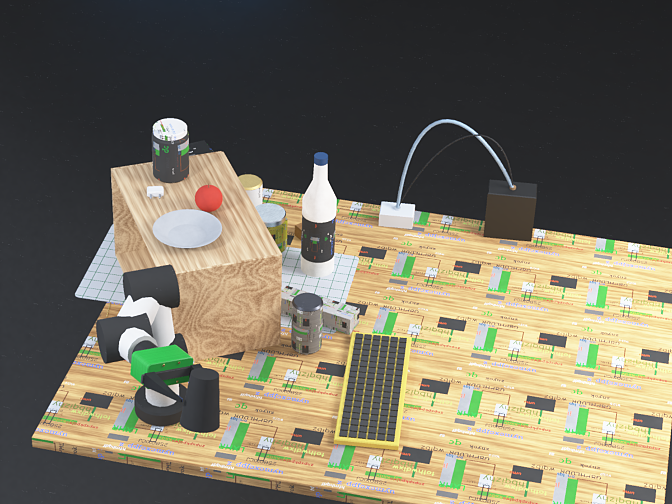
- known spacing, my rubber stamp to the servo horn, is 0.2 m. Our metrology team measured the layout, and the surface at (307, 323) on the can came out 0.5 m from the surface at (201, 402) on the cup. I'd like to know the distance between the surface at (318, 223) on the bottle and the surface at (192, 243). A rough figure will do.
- About 0.3 m.
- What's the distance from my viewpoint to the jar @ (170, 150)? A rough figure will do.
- About 3.4 m.
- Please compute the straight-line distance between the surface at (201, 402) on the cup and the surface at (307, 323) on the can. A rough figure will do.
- 0.5 m.
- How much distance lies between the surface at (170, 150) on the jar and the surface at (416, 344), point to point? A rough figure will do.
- About 0.6 m.
